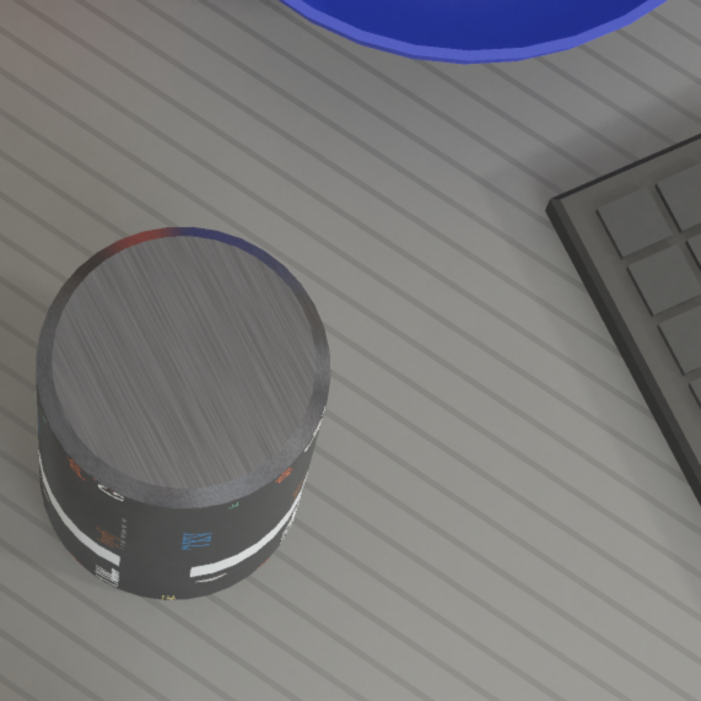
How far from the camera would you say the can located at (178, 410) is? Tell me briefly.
The camera is 78 centimeters from the can located at (178, 410).
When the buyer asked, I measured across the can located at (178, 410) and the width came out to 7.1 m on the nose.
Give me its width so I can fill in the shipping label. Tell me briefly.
Roughly 7.1 centimeters. The 7.1 m figure must have the wrong number or unit.
